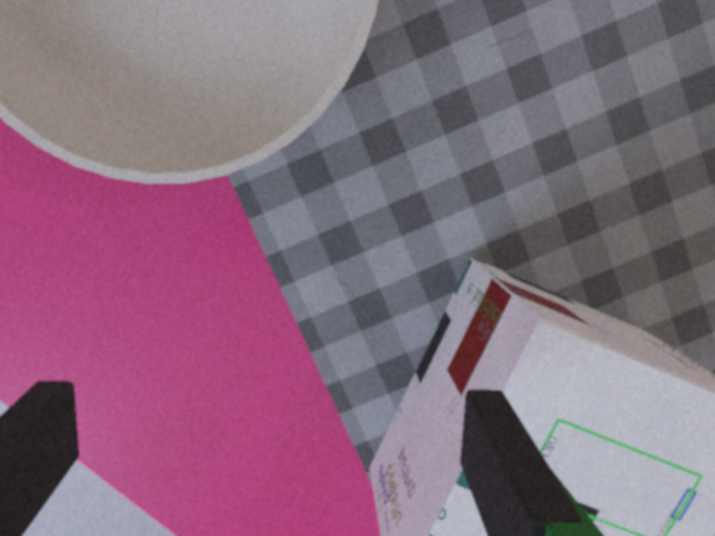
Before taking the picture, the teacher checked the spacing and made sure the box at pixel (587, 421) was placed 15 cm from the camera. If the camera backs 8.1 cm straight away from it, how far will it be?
That comes to 23.1 cm.

